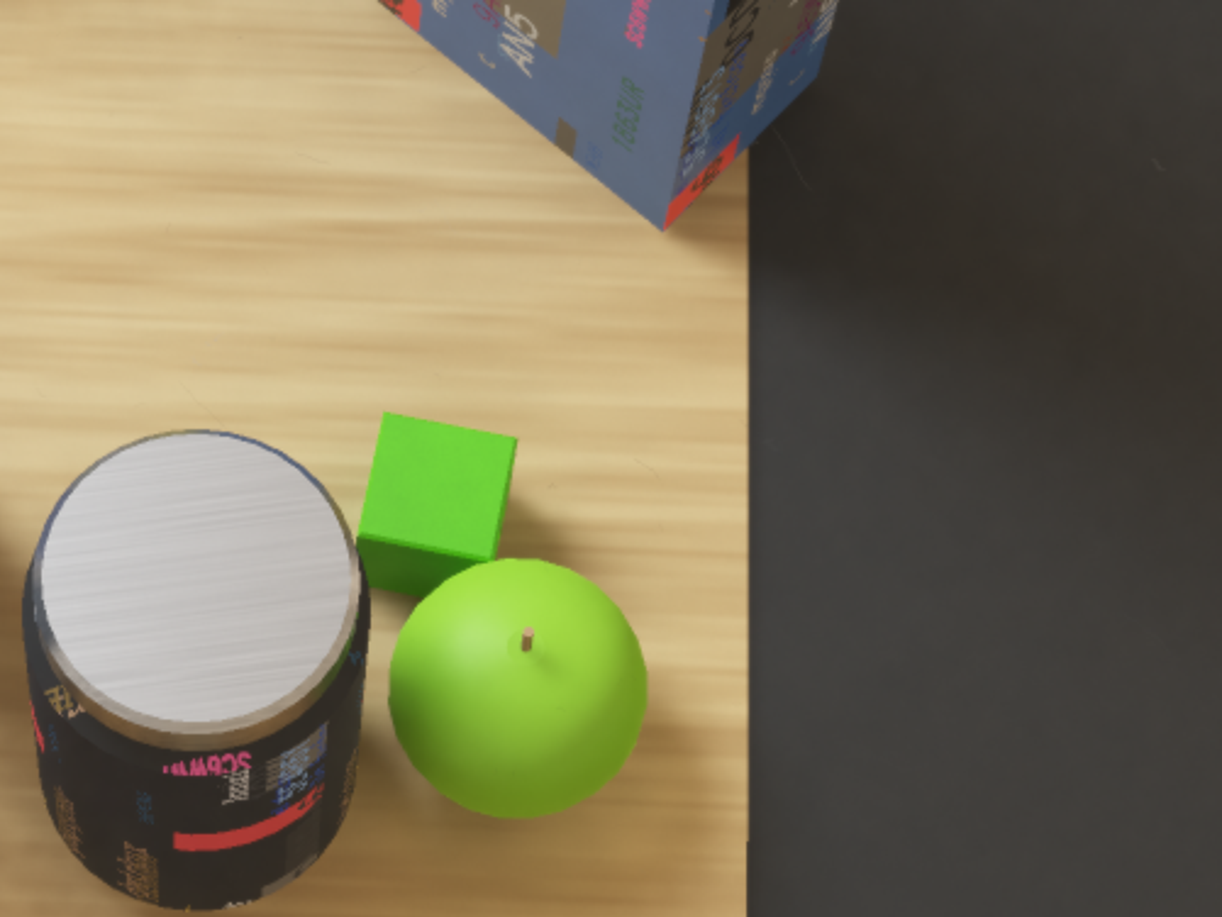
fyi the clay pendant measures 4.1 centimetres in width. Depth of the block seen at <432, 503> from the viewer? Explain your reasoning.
Real size ≈ 3.2 cm
Opposite edges: (367, 497), (501, 523)
Apparent size = √((501 − 367)² + (523 − 497)²) = 136 px
Focal length ≈ 4340 px
Distance from the camera = focal length × real size ÷ apparent size = 4340 × 3.2 ÷ 136 = 102.1 cm
